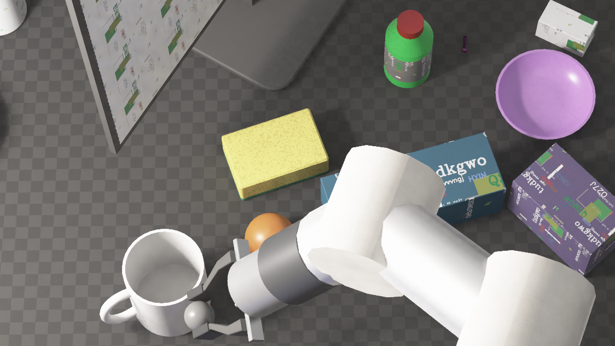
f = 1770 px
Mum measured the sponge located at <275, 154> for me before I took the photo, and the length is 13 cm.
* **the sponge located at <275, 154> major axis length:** 13 cm
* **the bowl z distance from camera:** 249 cm
